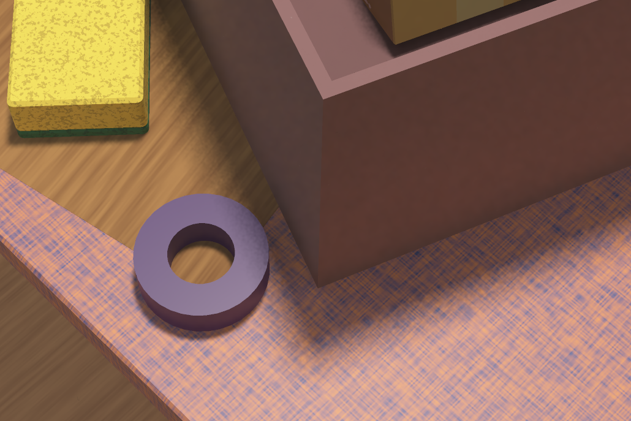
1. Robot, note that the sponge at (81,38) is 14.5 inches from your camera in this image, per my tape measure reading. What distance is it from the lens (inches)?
14.5 inches.
